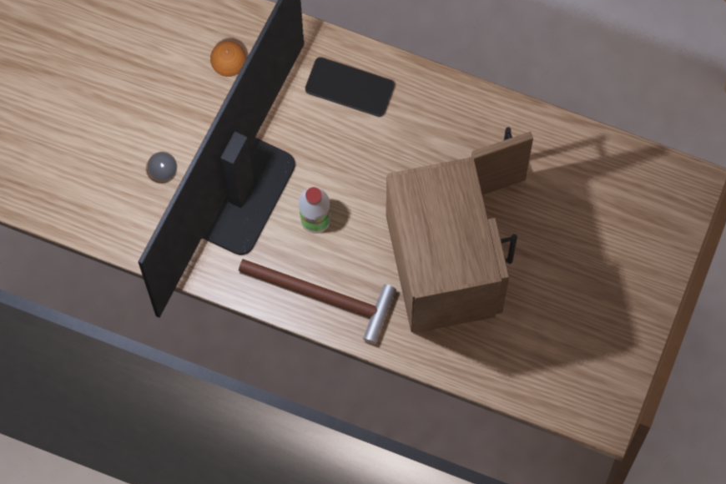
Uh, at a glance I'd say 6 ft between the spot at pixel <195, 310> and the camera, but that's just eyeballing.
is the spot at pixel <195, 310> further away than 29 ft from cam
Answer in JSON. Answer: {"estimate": false}
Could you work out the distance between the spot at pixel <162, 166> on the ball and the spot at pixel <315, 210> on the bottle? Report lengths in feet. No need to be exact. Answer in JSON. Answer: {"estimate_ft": 1}
